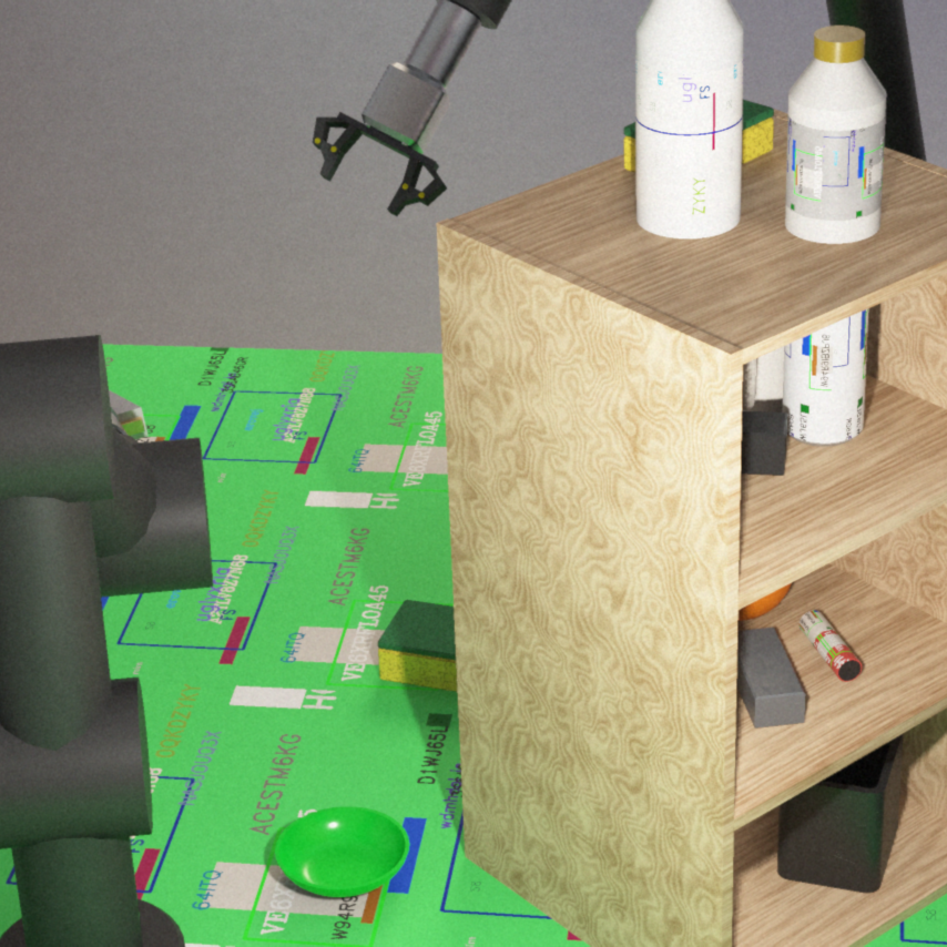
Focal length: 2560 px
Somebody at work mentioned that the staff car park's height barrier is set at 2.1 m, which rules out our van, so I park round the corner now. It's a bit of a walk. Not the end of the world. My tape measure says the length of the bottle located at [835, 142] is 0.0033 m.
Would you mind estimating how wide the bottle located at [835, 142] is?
Close to 0.06 m.

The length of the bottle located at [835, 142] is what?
I think there's been a mix-up: it looks like 0.13 m, not 0.0033 m.

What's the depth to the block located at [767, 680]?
Estimated at 1.69 m.

